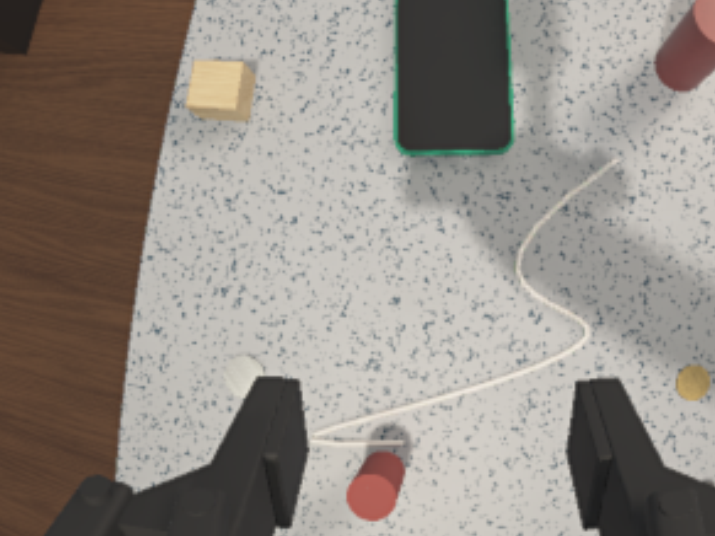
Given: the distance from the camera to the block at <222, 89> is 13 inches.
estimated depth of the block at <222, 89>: 13 inches
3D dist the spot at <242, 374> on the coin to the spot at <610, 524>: 11.1 inches
